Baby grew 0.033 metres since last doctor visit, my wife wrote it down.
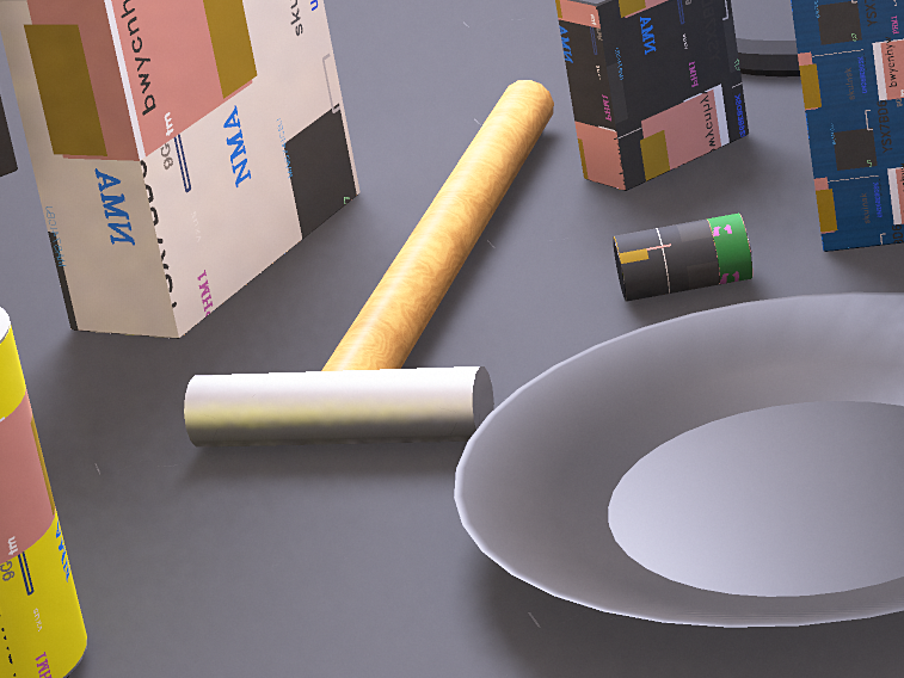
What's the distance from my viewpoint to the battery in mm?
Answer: 1013 millimeters
